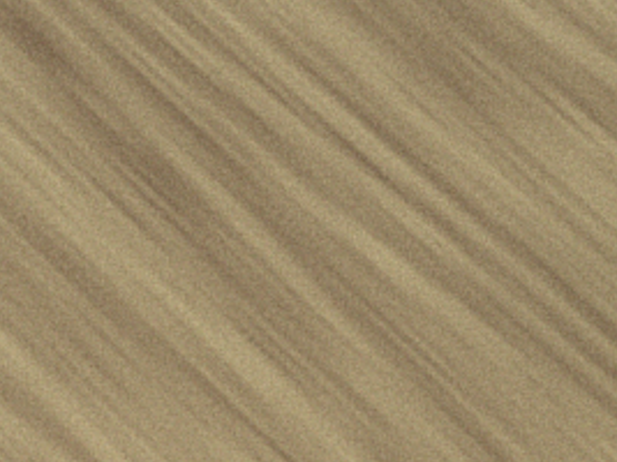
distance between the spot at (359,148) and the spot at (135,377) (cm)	9
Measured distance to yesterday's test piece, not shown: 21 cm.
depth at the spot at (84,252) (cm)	154
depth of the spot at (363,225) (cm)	155
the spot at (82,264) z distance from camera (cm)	154
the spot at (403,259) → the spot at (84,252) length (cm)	8
